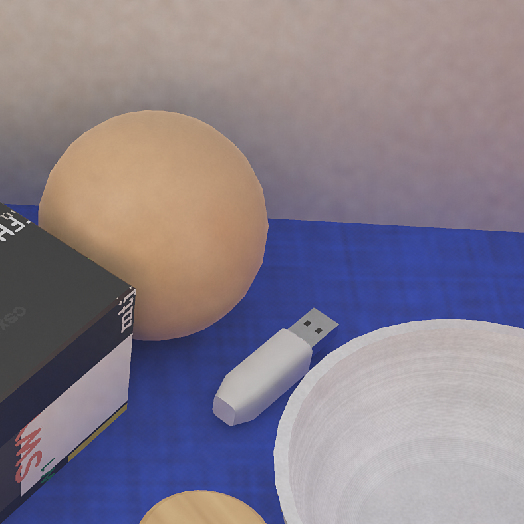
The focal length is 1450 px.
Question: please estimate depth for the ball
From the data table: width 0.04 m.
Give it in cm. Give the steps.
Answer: Actual span: about 4.0 cm (as stated)
Opposite edges: (90, 130), (236, 304)
Span in the image = sqrt((236 - 90)^2 + (304 - 130)^2) = 227 px
Depth = focal length * actual span / span in the image = 1450 * 4.0 / 227 = 25.6 cm
